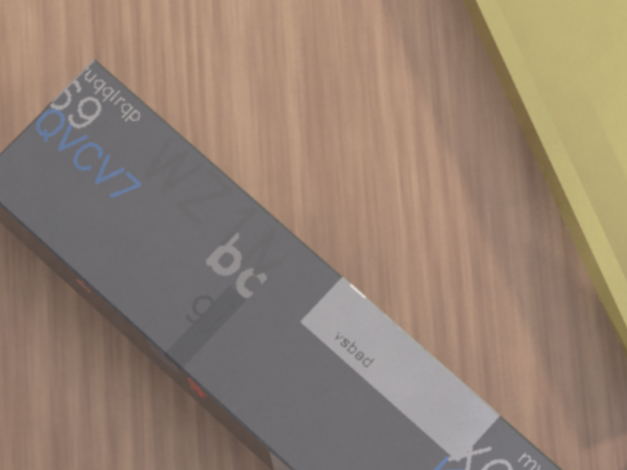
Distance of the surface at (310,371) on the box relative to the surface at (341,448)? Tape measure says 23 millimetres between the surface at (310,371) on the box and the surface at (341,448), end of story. I'll go with the given 23 millimetres.
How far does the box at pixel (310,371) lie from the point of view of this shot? The camera is 588 millimetres from the box at pixel (310,371).
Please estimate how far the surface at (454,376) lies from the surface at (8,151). 141 millimetres
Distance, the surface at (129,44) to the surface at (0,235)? It comes to 71 millimetres.
